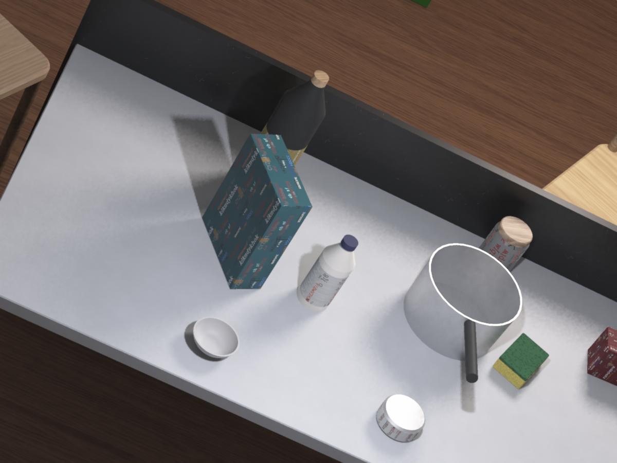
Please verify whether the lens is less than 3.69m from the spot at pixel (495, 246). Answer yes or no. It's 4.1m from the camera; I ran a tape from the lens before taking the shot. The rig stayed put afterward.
No.
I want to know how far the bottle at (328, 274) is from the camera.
3.75m.
